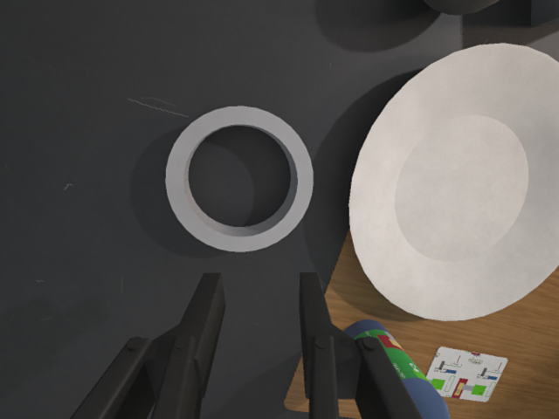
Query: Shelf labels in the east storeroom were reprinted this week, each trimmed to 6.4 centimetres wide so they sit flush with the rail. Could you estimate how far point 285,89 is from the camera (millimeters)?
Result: 216 mm
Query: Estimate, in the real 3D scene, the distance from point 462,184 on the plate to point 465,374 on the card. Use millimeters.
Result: 198 mm
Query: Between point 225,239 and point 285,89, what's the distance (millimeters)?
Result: 115 mm
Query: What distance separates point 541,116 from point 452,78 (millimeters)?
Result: 91 mm
